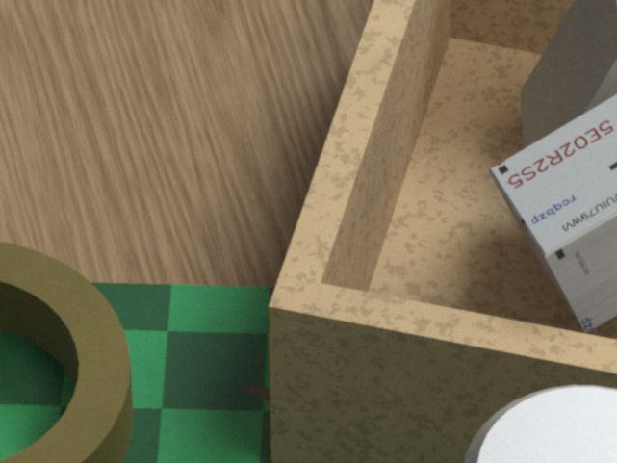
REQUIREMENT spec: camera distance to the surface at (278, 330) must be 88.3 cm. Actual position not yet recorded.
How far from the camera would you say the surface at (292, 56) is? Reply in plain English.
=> Estimated at 131 cm.
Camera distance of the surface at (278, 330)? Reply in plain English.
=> Somewhere near 114.2 cm.
